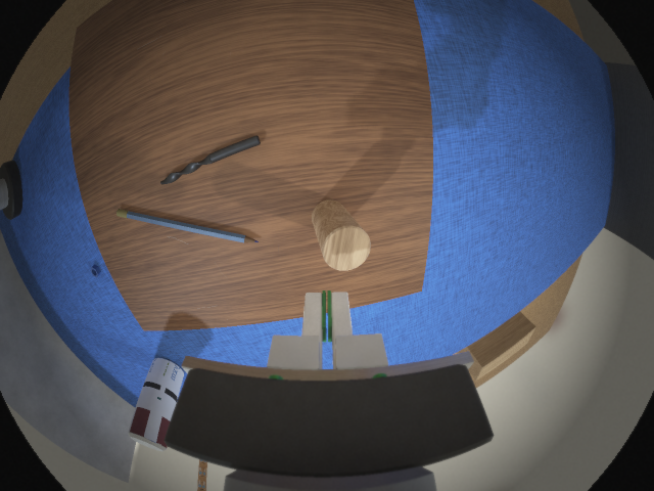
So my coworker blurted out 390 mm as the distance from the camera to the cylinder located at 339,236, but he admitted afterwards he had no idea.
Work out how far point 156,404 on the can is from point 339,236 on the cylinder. approximately 300 mm
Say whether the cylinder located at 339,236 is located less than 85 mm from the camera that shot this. no
